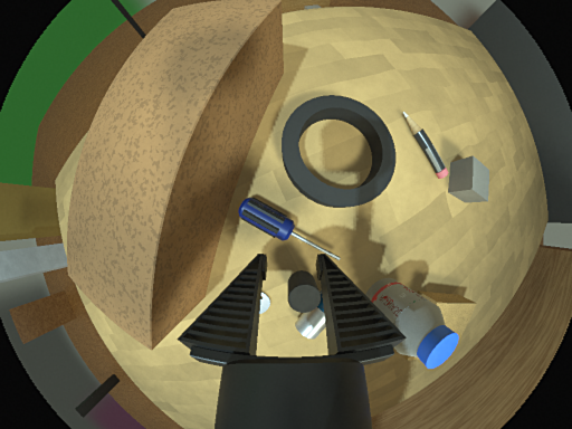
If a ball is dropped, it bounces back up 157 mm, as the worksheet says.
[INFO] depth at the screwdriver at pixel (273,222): 152 mm
